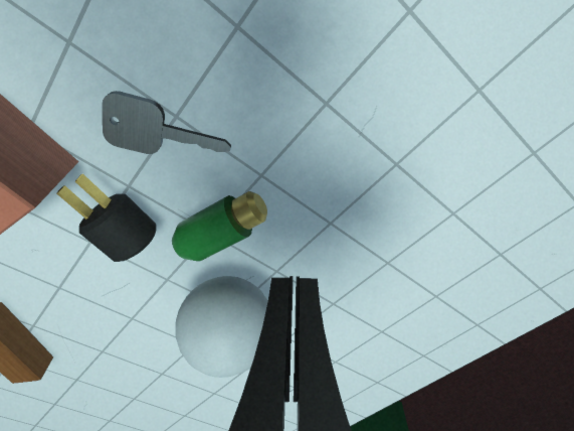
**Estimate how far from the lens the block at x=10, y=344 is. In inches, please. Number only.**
9.9

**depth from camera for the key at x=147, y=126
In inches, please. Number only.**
6.8

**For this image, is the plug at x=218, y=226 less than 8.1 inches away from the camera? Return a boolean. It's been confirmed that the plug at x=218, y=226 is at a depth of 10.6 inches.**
False

